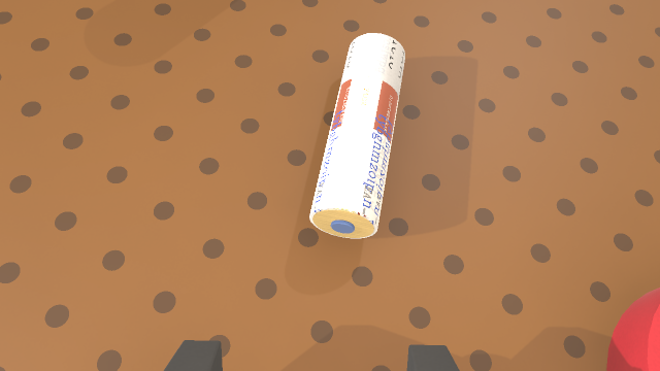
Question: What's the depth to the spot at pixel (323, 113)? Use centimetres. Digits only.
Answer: 18.3

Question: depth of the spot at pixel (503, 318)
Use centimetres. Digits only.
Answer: 15.3

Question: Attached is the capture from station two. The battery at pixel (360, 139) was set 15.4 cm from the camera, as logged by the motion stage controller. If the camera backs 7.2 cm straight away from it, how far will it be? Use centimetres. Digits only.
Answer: 22.6

